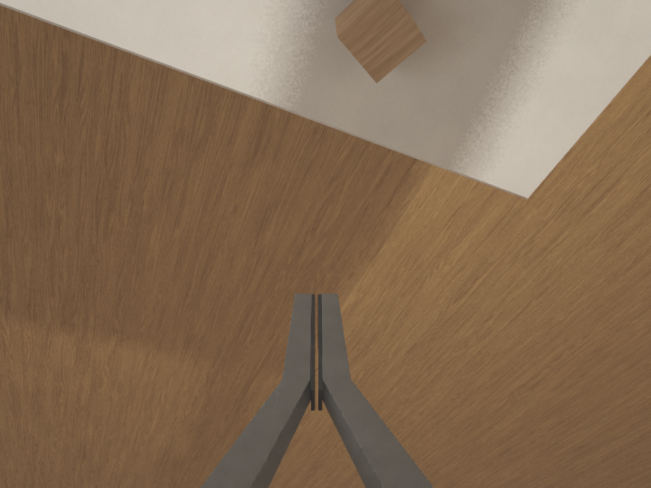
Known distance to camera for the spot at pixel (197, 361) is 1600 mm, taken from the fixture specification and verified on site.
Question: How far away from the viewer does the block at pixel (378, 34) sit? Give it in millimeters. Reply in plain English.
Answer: The camera is 185 mm from the block at pixel (378, 34).

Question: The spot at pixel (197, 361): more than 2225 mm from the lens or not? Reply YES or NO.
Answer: NO

